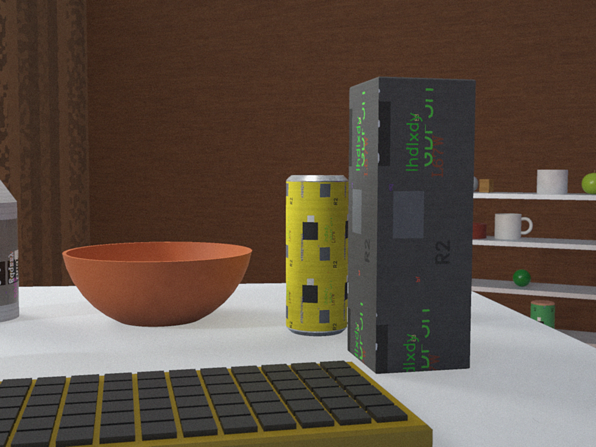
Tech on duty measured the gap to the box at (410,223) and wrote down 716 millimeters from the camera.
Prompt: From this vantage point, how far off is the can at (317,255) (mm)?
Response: 870

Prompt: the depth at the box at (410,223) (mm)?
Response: 716

